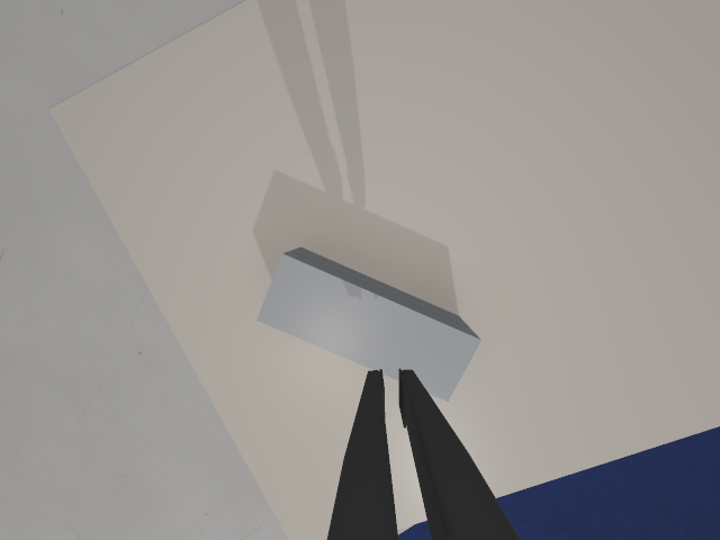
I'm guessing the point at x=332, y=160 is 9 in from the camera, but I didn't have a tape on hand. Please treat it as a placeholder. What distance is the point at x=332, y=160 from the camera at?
7.2 in.
